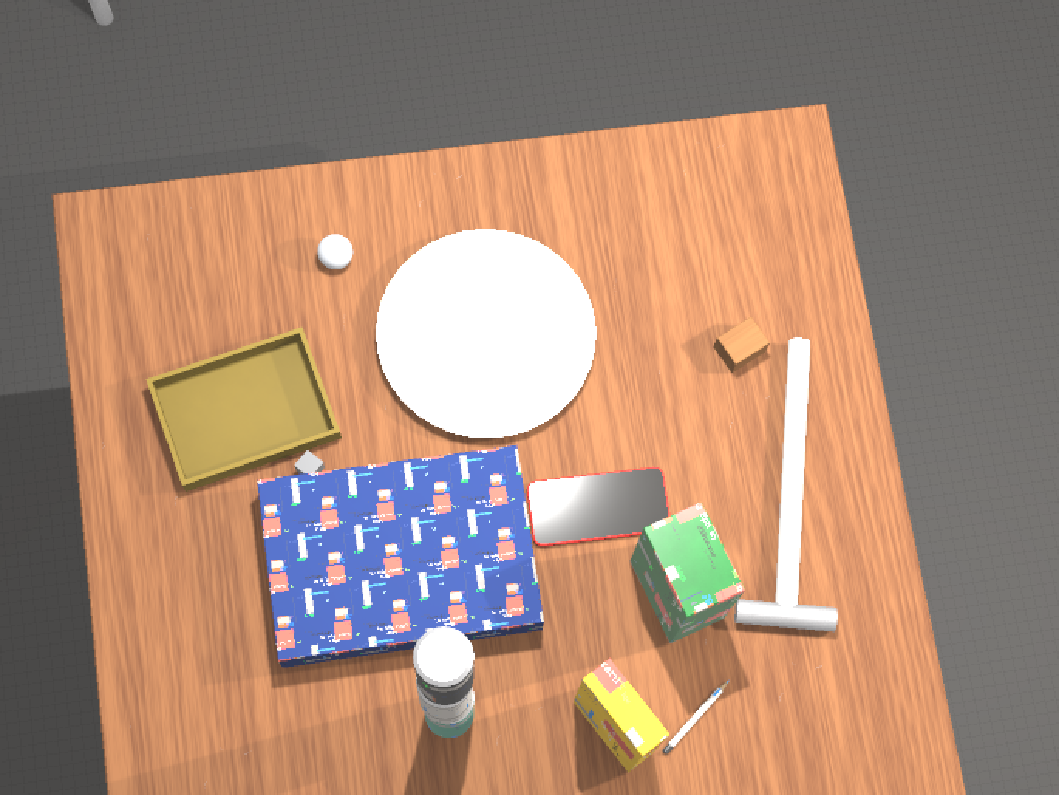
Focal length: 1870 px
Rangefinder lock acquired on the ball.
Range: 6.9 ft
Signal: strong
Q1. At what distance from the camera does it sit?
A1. 6.9 ft

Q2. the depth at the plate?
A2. 7 ft

